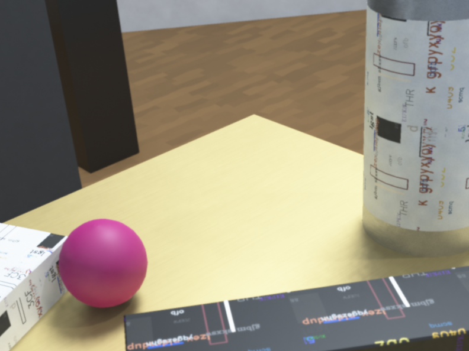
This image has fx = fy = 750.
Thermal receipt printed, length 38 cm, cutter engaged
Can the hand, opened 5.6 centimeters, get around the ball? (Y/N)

Y.

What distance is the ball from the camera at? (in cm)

About 34.3 centimeters.

